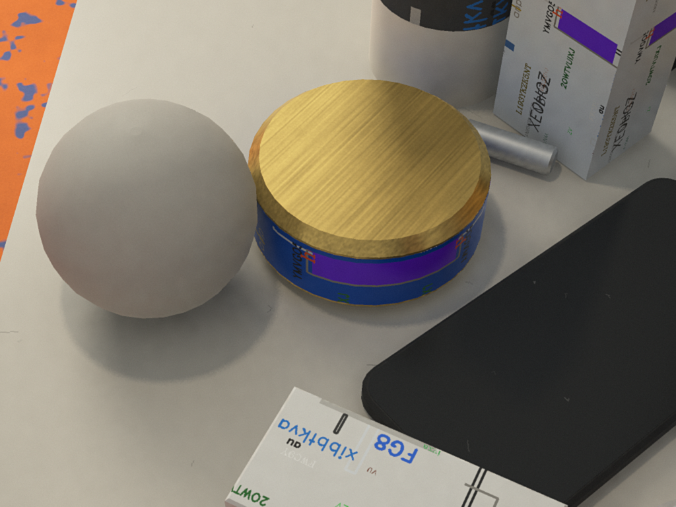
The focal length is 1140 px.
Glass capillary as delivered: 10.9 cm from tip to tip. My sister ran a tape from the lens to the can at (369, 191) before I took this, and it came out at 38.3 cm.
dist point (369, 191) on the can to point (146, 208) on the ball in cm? roughly 8.1 cm
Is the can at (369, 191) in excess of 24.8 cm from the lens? yes
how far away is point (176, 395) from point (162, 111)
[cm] roughly 9.2 cm
